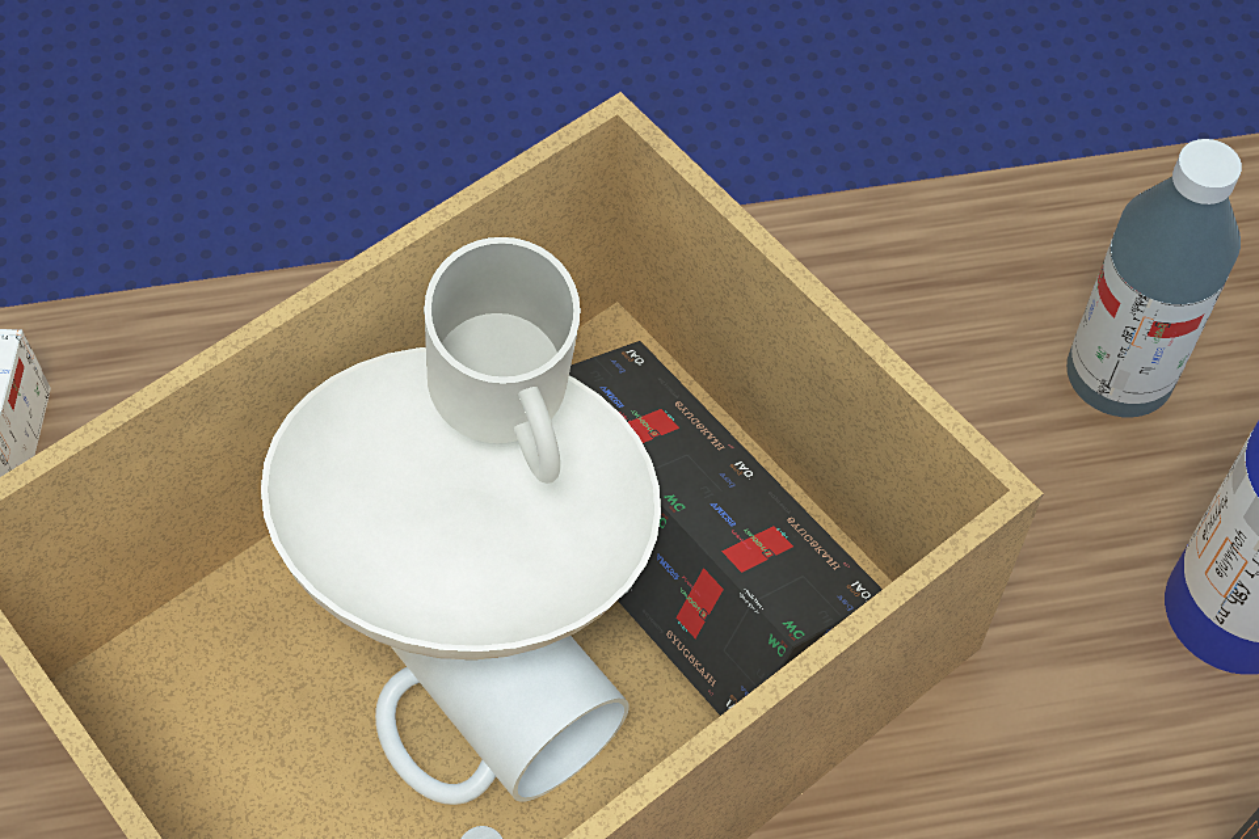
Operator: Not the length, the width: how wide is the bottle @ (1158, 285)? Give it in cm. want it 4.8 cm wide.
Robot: Around 6 cm
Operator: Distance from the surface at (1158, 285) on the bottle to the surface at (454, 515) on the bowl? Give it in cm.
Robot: Around 37.4 cm
